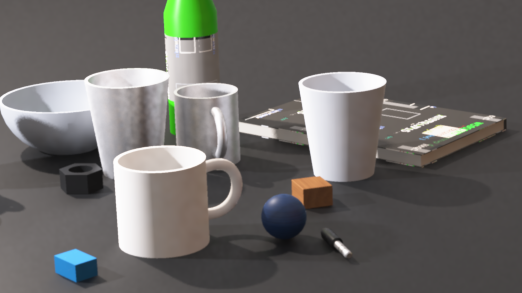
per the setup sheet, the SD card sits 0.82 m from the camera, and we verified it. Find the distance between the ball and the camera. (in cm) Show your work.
Physical size: about 3.9 cm
Edge pixels: (261, 216), (306, 216)
Apparent size = 306 - 261 = 45 px
Focal length: about 1320 px
Depth = focal length * physical size / apparent size = 1320 * 3.9 / 45 = 114.4 cm
